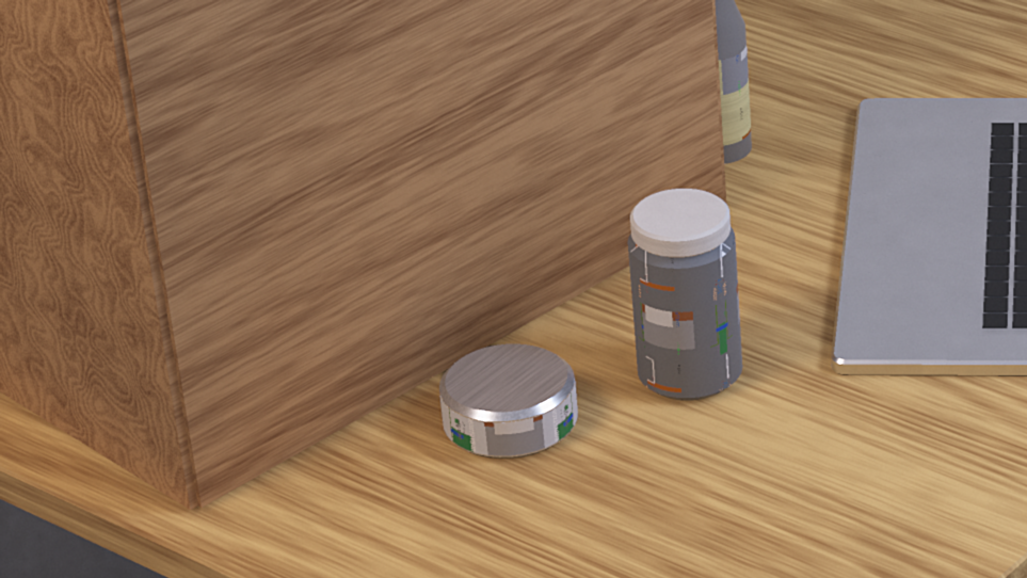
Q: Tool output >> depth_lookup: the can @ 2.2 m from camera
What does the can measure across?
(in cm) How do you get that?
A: Distance from the camera ≈ 220.0 cm (as stated)
Edge pixels: (442, 407), (575, 395)
Span in pixels = sqrt((575 - 442)^2 + (407 - 395)^2) = 134 px
Focal length ≈ 3600 px
Actual span = distance from the camera * span in pixels / focal length = 220.0 * 134 / 3600 = 8.2 cm
